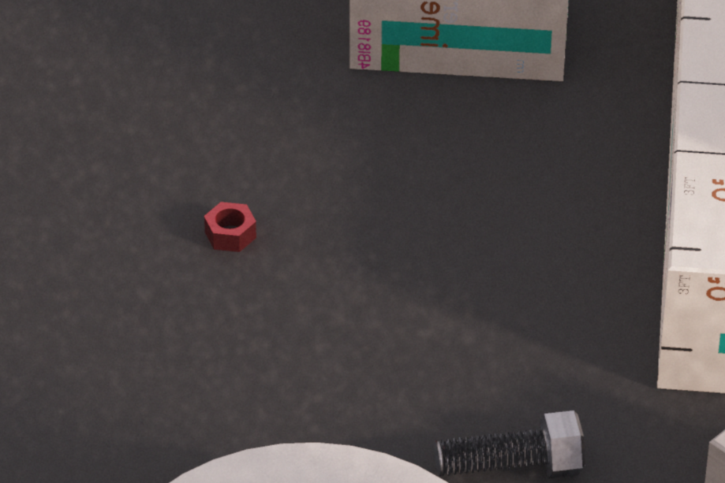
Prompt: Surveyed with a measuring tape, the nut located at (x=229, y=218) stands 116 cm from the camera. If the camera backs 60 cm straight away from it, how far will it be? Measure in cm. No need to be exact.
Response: 176 cm

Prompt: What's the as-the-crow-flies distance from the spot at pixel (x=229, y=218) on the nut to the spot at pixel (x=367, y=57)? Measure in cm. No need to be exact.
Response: ~9 cm

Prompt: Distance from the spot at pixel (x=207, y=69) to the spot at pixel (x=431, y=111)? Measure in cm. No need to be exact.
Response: ~8 cm

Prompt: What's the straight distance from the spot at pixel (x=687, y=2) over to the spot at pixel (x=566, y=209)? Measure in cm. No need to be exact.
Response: ~8 cm

